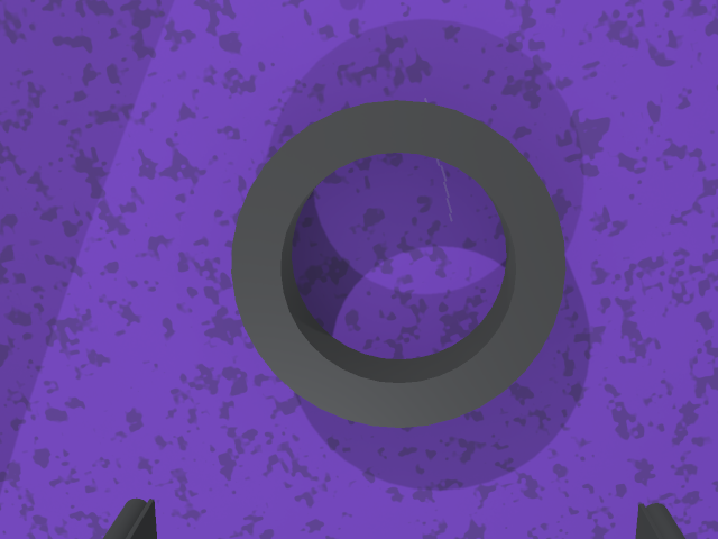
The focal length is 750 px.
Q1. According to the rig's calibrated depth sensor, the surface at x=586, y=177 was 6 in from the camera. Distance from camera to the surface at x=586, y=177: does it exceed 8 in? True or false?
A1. false

